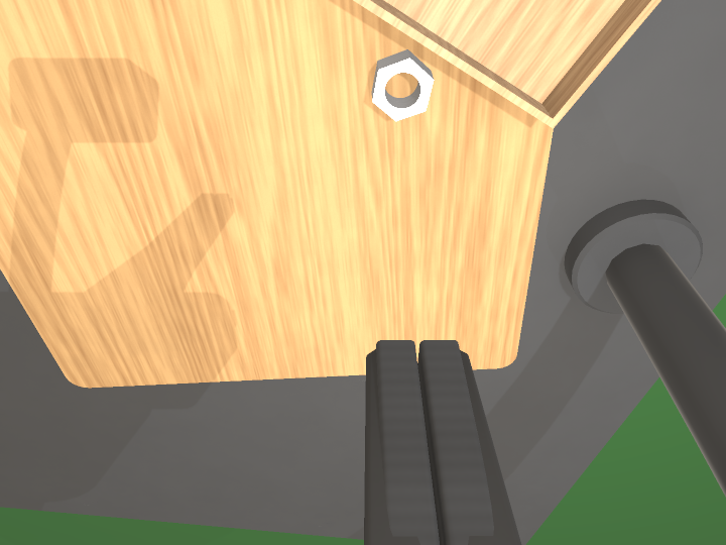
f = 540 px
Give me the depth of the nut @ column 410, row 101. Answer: Roughly 318 mm from the viewpoint.
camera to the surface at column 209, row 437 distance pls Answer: Around 538 mm.
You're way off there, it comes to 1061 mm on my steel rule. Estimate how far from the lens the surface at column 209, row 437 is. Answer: The camera is 1061 mm from the surface at column 209, row 437.
